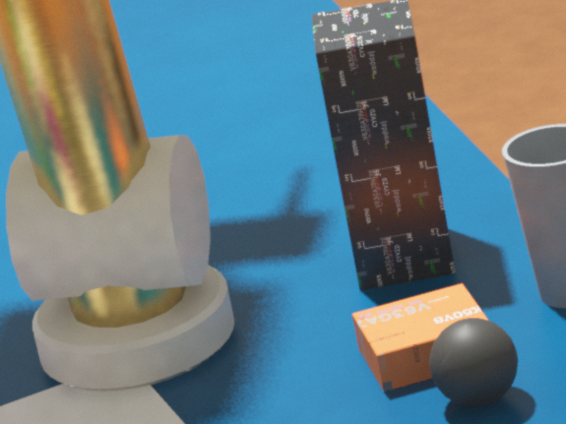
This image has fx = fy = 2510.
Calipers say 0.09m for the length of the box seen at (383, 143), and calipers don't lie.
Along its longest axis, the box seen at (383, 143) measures 0.09m.
